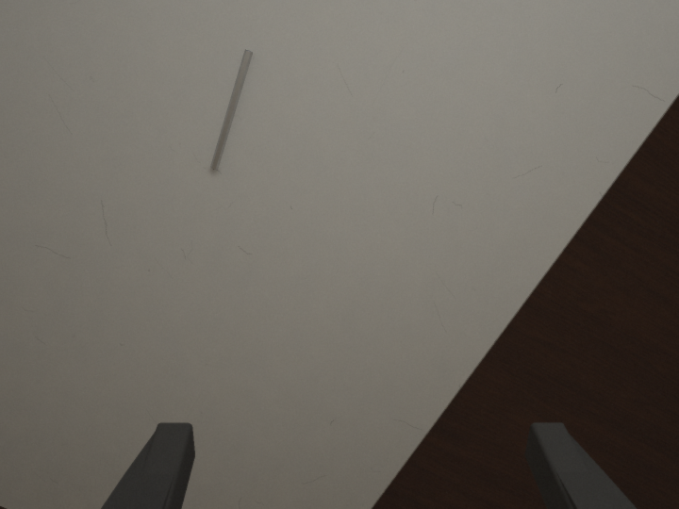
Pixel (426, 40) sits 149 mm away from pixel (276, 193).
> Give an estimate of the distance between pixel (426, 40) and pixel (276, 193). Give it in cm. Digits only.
14.9
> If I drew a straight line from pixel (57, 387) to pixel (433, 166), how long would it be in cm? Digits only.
34.8
